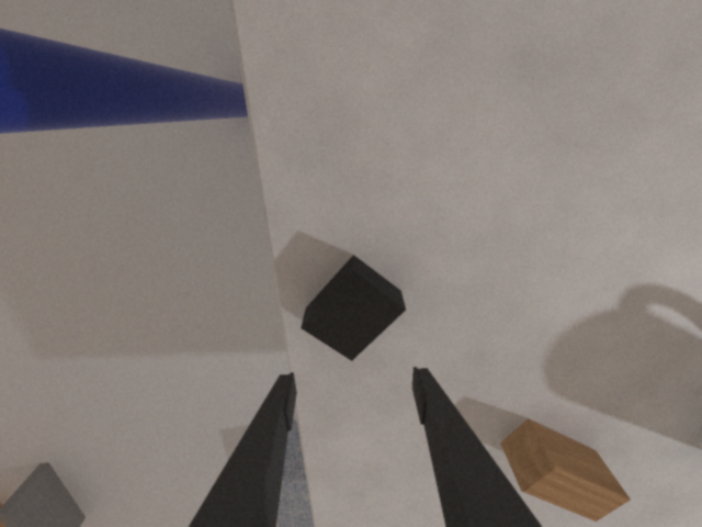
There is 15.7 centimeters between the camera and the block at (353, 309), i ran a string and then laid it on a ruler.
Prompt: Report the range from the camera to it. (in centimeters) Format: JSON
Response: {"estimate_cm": 15.7}

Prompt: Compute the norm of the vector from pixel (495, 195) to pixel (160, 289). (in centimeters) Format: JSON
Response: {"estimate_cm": 137.3}

